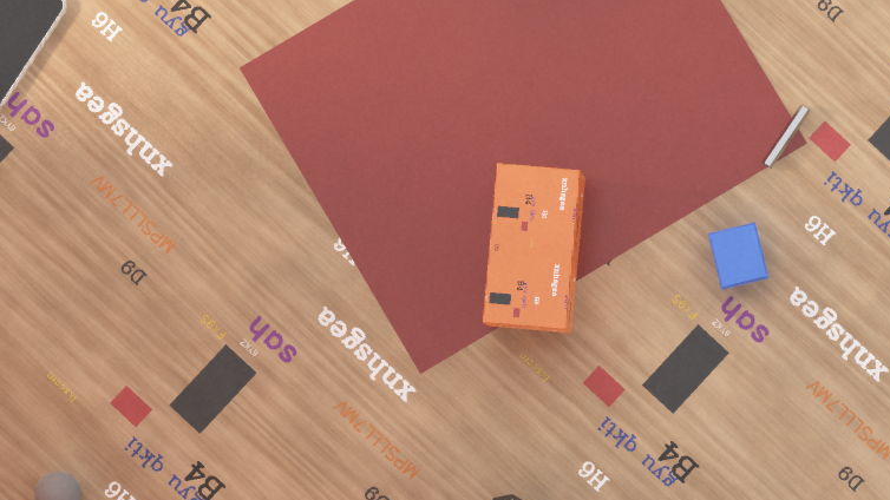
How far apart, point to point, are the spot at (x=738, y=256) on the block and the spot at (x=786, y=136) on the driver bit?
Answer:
0.11 m
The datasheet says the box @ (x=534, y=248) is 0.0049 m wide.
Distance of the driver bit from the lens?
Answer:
2.48 m
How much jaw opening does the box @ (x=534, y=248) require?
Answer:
About 0.07 m, going by the photo. Is 0.0049 m a typo?
